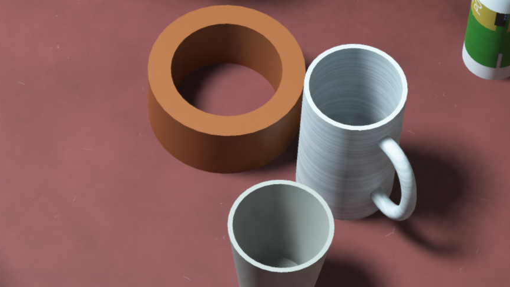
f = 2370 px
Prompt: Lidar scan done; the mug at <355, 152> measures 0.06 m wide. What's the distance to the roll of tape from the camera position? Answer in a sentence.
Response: The camera is separated from the roll of tape by 1.49 m.

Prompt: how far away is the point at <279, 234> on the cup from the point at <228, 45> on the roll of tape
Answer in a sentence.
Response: The point at <228, 45> on the roll of tape and the point at <279, 234> on the cup are 0.14 m apart.

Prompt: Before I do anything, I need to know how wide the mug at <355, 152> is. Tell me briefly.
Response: The mug at <355, 152> has a width of 0.06 m.

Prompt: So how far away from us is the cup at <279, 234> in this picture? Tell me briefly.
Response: The depth of the cup at <279, 234> is 1.4 m.

